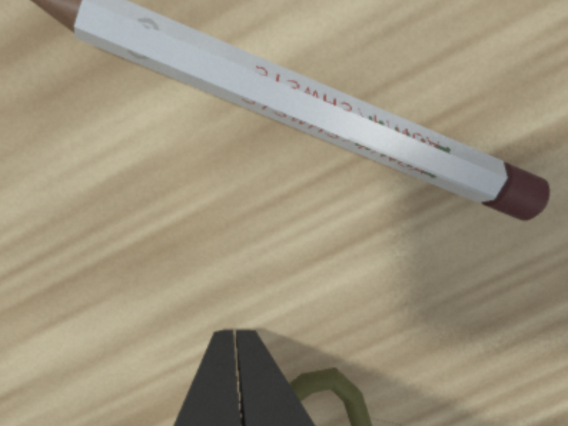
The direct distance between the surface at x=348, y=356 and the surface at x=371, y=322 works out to 0.9 cm.
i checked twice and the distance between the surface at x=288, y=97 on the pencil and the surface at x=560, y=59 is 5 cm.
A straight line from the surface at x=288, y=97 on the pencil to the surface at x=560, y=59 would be 5 cm long.
